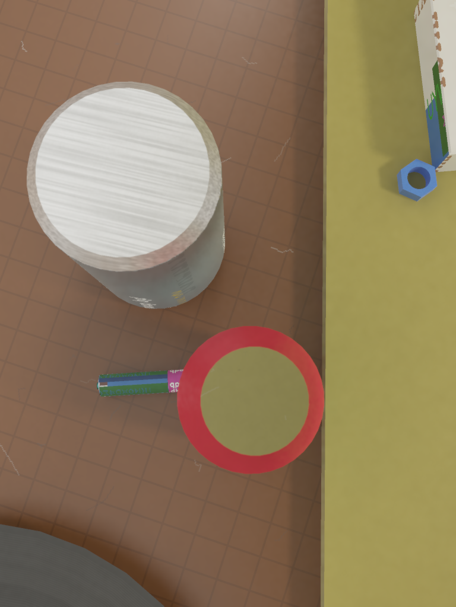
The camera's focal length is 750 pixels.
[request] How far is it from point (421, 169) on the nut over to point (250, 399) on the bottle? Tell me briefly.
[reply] Close to 192 millimetres.
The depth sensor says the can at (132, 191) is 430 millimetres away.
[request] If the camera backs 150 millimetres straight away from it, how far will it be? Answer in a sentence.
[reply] That comes to 580 millimetres.
